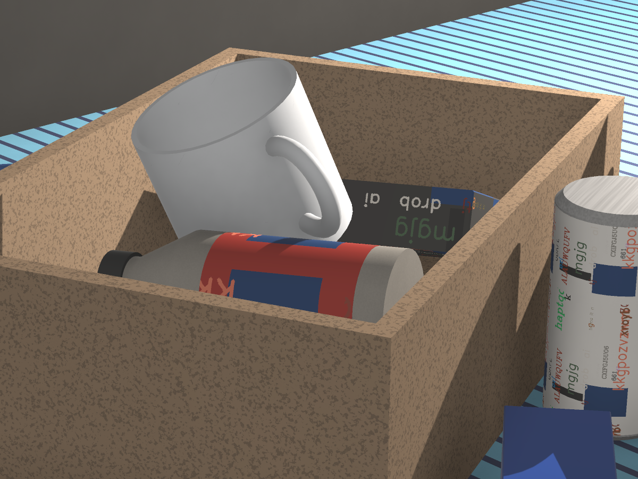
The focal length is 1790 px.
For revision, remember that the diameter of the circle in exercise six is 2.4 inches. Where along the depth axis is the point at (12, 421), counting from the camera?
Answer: 32.6 inches.
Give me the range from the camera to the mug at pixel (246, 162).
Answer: 34.3 inches.
